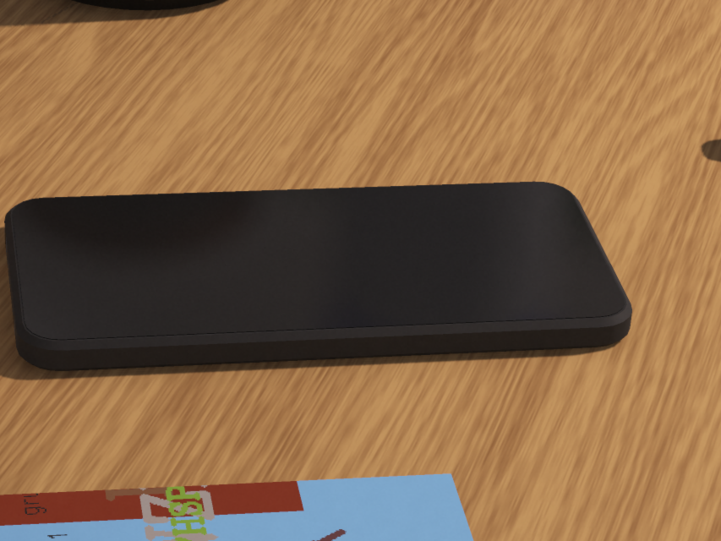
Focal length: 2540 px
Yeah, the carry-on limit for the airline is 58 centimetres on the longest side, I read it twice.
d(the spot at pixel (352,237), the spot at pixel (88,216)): 6 centimetres
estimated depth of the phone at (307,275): 60 centimetres
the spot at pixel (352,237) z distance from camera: 62 centimetres
